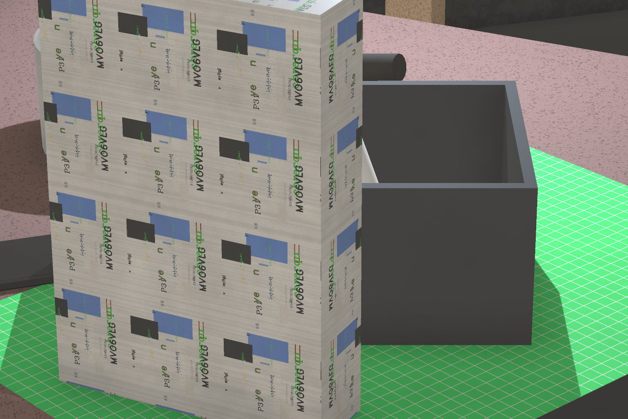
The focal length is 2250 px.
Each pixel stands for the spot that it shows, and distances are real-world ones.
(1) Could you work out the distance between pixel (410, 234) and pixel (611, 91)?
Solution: 0.53 m.
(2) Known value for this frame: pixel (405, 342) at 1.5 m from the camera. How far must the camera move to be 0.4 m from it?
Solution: 1.1 m.
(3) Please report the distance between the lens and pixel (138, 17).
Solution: 1.32 m.
